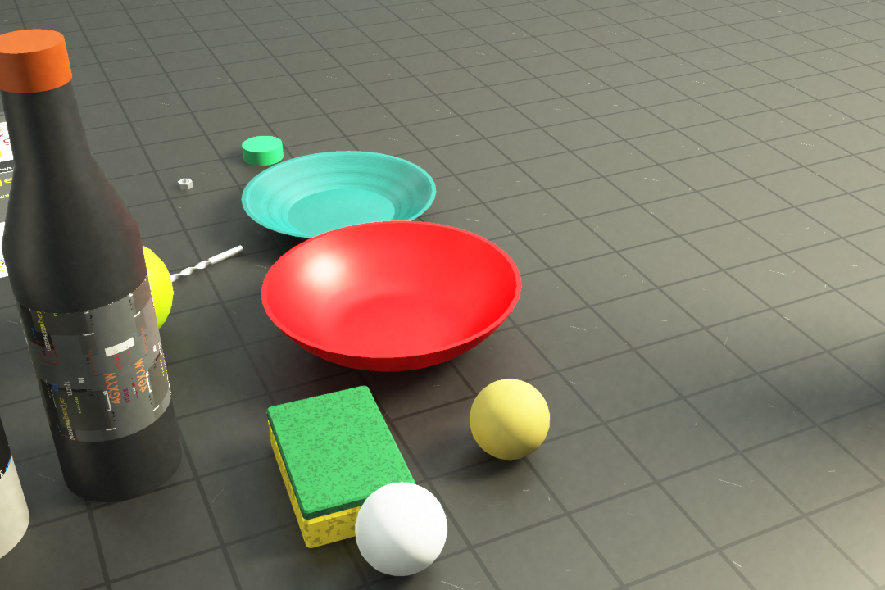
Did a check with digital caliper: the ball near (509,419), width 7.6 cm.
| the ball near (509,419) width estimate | 7.6 cm |
